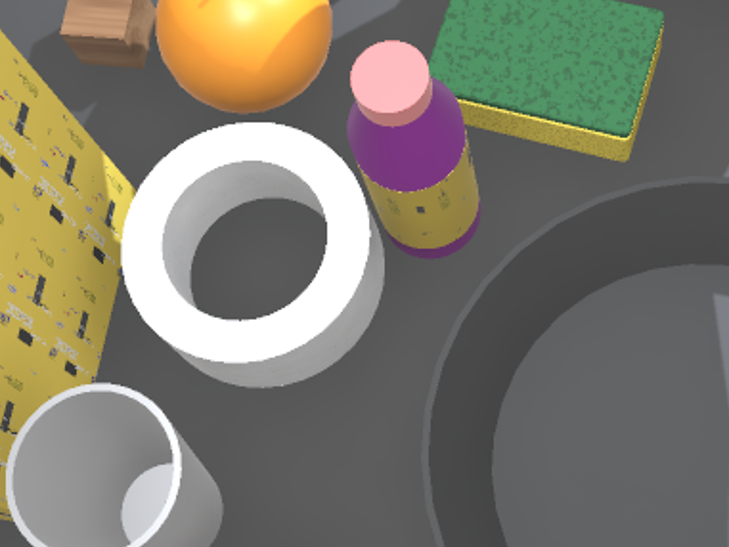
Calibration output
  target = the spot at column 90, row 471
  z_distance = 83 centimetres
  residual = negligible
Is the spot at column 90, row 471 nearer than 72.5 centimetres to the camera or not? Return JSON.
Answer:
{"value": false}
